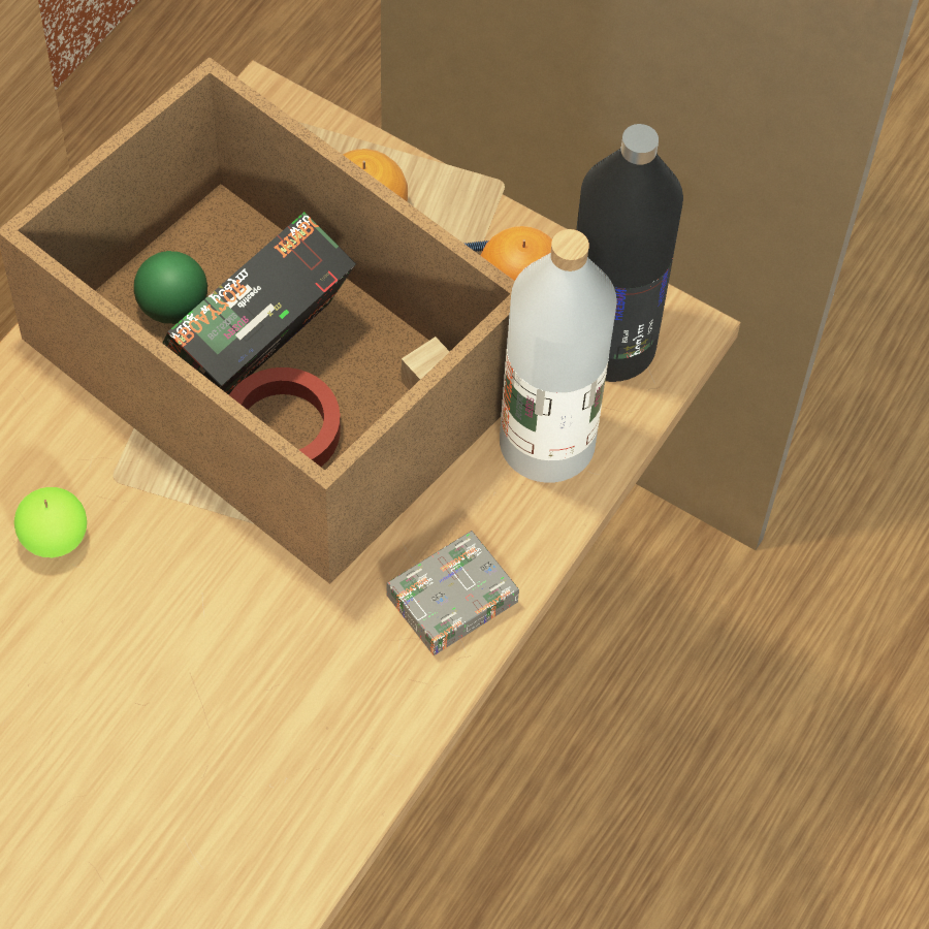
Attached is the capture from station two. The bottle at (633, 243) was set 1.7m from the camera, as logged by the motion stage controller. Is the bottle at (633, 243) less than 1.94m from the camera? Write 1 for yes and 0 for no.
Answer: 1
